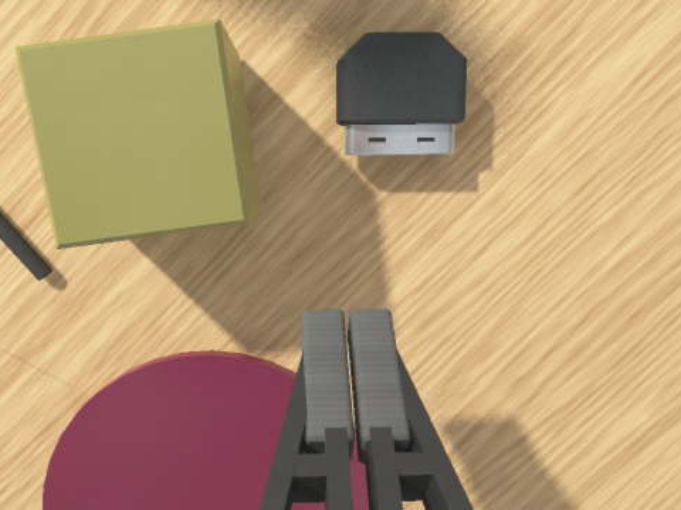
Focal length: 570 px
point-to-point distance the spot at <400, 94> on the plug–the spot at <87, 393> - 11.3 cm
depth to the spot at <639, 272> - 15.7 cm
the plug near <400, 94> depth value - 13.1 cm
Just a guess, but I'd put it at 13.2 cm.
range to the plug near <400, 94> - 13.1 cm
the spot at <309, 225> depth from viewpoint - 14.8 cm
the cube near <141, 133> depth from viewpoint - 10.4 cm
